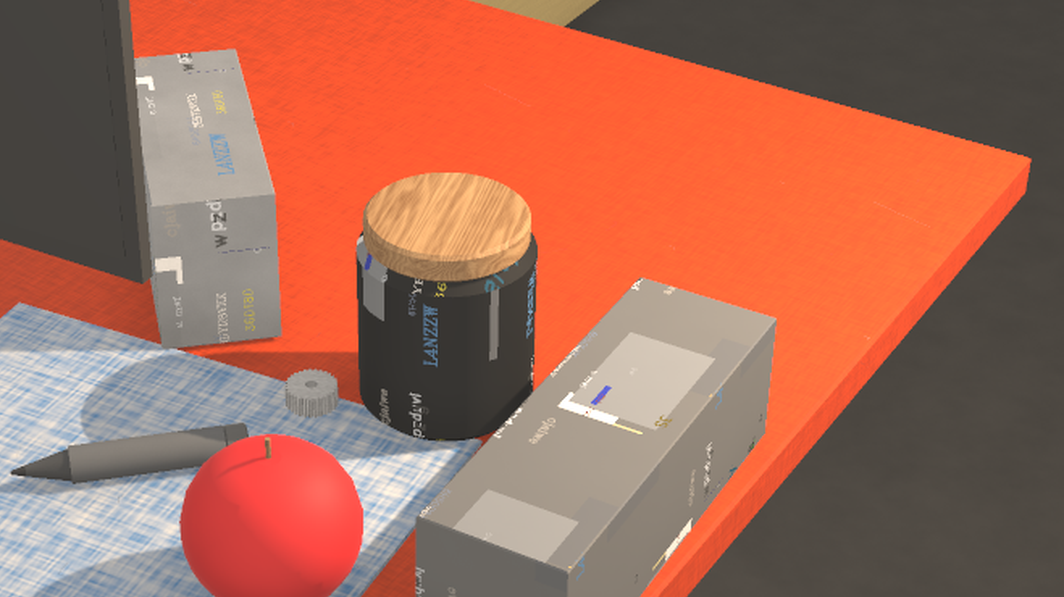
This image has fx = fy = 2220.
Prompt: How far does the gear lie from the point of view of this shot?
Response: Somewhere near 44.3 in.

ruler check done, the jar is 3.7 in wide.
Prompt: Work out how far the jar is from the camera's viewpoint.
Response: Depth: 45 in.

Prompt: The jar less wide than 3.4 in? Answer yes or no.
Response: no

